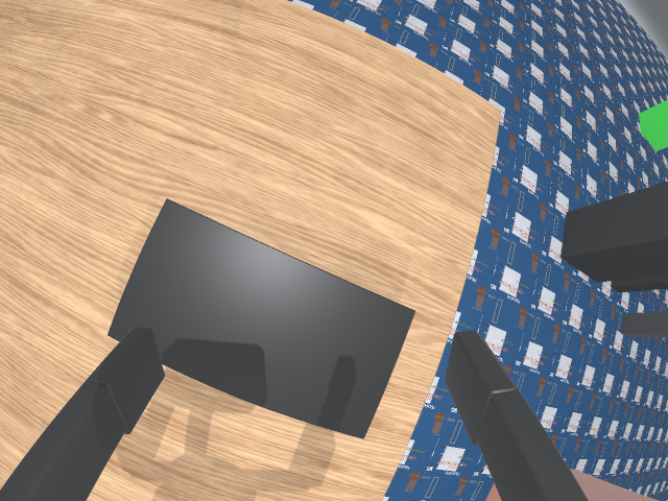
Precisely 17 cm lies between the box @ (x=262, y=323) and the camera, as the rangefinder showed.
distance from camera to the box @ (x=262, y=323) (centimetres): 17
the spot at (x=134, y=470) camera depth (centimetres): 16
